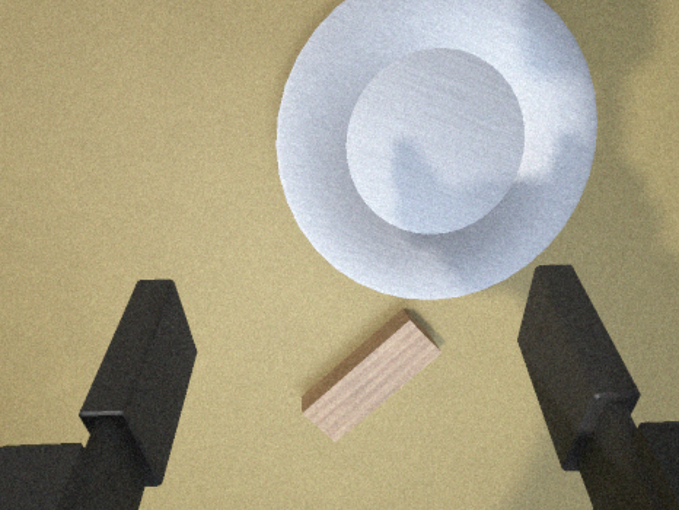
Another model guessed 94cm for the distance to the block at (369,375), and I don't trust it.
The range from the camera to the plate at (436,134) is 38.9cm.
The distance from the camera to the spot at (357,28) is 35.5cm.
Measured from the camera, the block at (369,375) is 41.8cm away.
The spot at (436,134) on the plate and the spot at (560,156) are 9.6cm apart.
